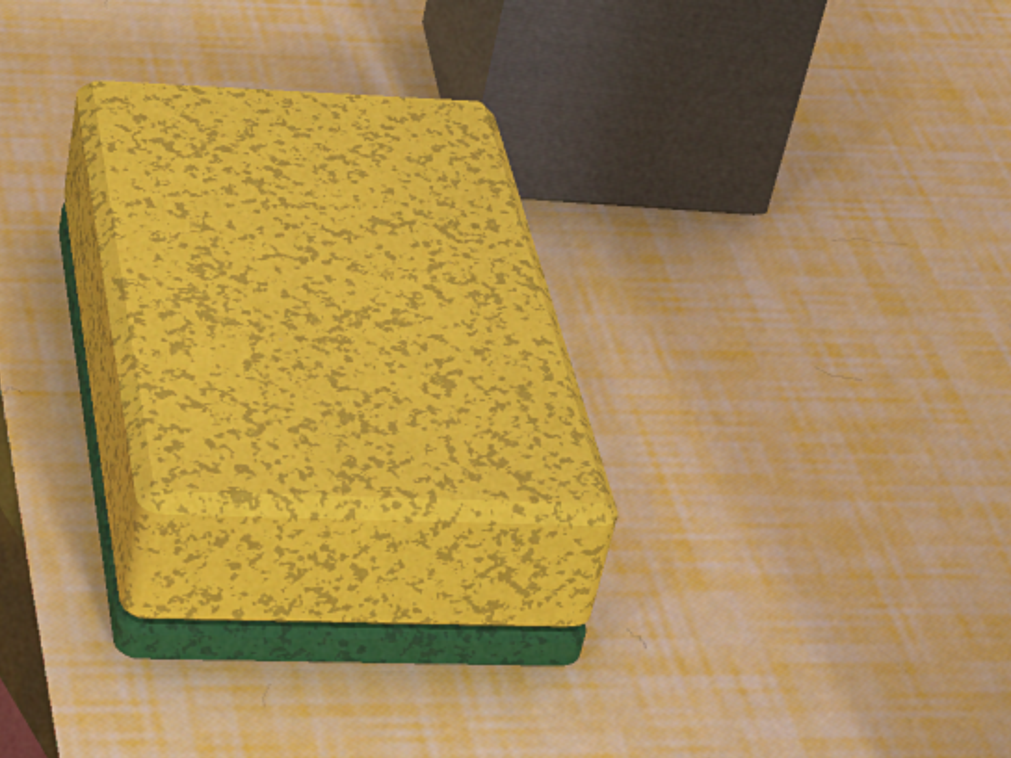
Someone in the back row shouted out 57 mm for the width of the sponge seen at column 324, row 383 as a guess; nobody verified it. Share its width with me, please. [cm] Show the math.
Distance: about 45.6 cm
Edge pixels: (76, 369), (574, 377)
Span in pixels = sqrt((574 - 76)^2 + (377 - 369)^2) = 498 px
Focal length: about 3410 px
Real span = distance * span in pixels / focal length = 45.6 * 498 / 3410 = 6.7 cm
